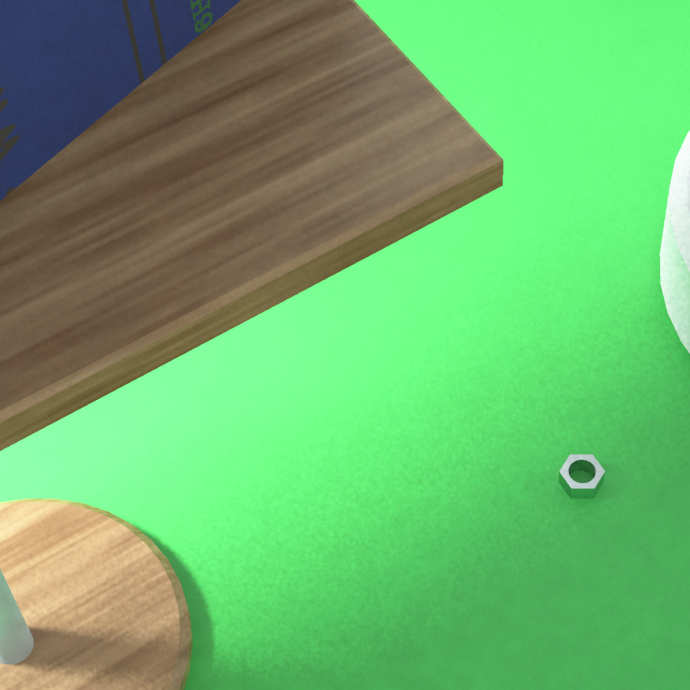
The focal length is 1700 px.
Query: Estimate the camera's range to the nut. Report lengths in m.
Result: 0.416 m.
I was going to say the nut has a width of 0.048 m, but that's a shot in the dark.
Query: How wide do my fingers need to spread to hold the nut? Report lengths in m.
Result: 0.011 m.
